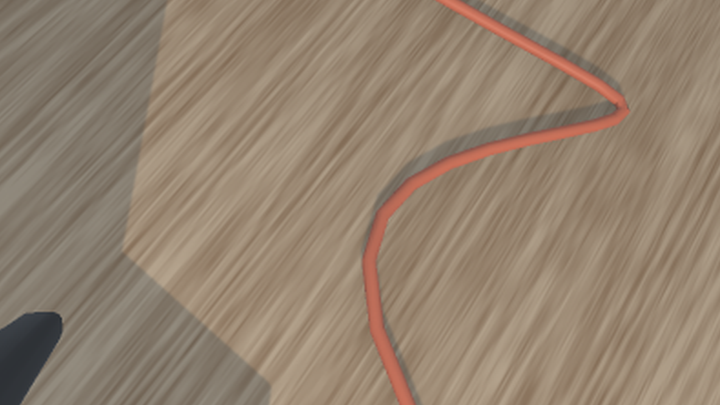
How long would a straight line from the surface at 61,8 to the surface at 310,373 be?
14.1cm
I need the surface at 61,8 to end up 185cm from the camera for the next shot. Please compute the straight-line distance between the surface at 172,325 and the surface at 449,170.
10.5cm
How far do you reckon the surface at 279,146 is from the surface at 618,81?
13.3cm
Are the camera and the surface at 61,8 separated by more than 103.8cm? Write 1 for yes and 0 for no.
0
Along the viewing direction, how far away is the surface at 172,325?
26.3cm
